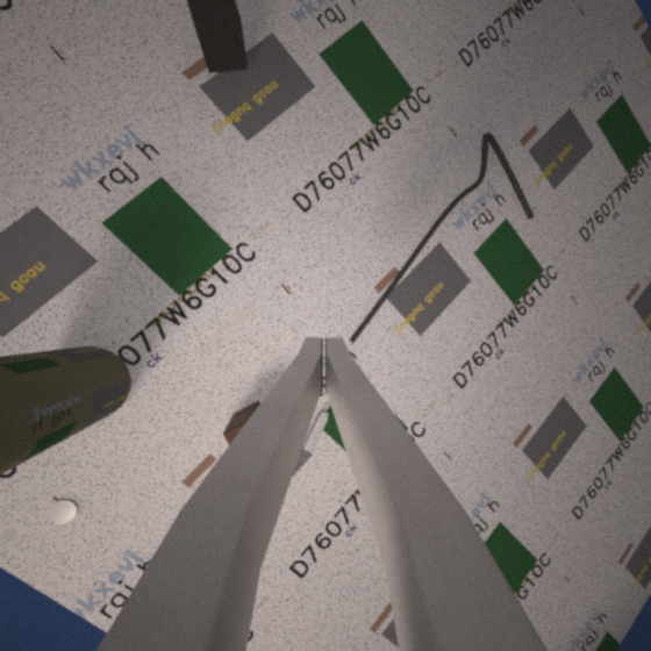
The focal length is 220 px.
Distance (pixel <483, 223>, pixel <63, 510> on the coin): 0.517 metres.
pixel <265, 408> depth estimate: 0.073 metres.
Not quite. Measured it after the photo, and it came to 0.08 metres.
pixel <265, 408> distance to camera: 0.08 metres.
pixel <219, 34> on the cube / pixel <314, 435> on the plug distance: 0.403 metres.
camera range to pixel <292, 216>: 0.254 metres.
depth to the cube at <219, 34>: 0.207 metres.
